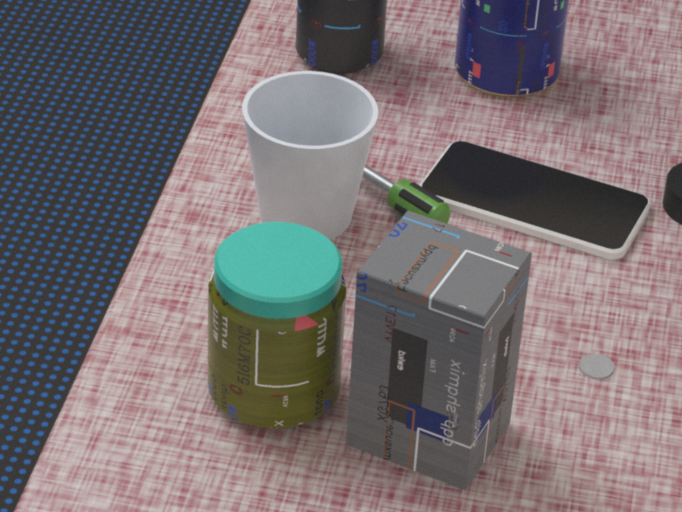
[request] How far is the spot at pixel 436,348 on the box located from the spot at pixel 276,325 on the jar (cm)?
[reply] 9.1
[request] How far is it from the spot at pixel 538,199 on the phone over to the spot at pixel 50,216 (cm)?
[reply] 119.3
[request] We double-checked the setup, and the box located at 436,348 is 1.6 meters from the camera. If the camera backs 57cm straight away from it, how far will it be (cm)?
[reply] 217
